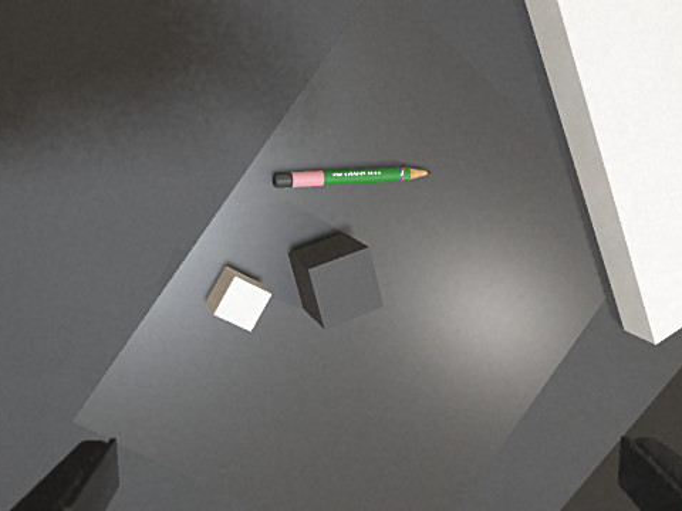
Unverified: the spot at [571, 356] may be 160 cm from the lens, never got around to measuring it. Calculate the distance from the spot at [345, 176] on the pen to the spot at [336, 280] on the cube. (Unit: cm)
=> Approximately 6 cm
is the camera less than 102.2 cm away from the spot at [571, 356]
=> Yes
